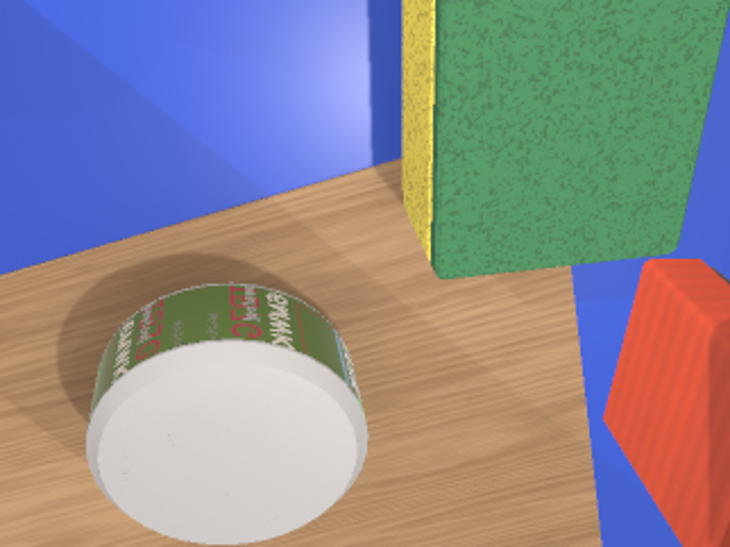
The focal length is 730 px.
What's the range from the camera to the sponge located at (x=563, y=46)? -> 16.2 cm
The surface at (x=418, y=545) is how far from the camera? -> 31.9 cm
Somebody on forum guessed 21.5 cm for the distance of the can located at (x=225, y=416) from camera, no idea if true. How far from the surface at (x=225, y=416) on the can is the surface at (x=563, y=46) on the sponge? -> 13.1 cm
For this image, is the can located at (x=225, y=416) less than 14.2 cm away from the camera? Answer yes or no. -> No
